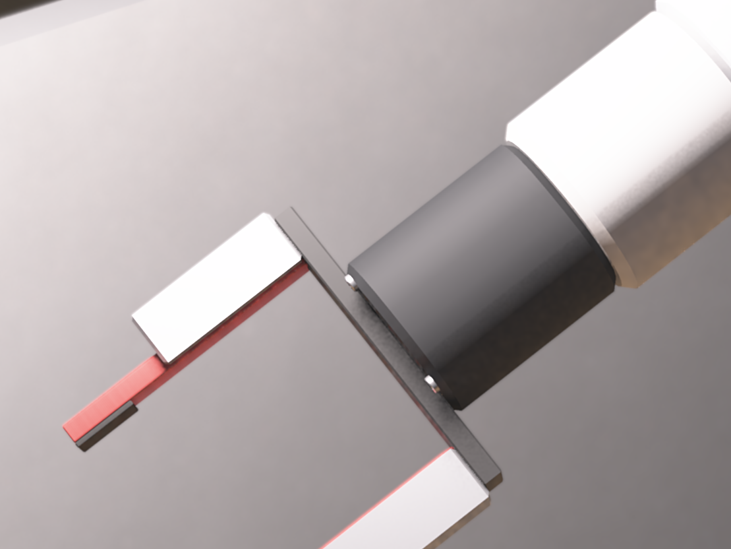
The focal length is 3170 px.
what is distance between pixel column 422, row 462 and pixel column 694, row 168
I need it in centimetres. 52 cm
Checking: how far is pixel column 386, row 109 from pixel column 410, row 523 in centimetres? 43 cm
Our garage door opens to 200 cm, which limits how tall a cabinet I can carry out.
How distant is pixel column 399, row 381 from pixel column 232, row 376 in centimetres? 40 cm
